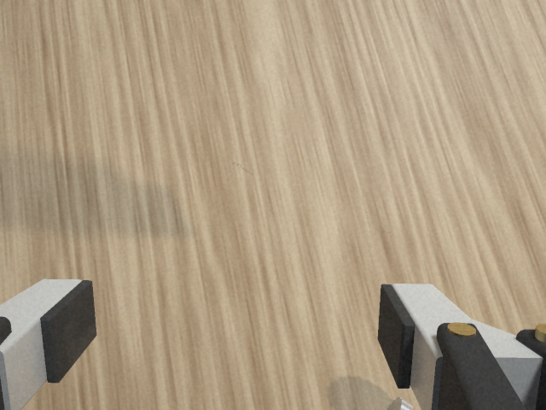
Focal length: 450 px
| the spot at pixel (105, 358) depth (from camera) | 0.154 m. |
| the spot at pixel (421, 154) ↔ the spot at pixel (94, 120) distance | 0.127 m. |
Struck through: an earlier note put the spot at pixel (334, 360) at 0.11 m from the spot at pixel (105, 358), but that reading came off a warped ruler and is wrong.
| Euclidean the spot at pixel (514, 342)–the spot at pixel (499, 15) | 0.158 m. |
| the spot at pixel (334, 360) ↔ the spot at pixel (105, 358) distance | 0.078 m. |
